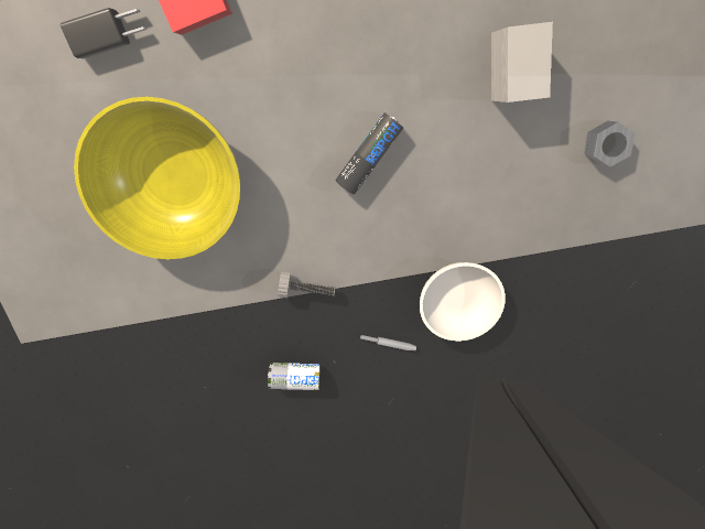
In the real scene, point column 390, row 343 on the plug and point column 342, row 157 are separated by 7 in, point to point.
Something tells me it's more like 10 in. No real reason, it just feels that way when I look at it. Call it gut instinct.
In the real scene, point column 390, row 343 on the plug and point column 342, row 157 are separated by 7 in, point to point.
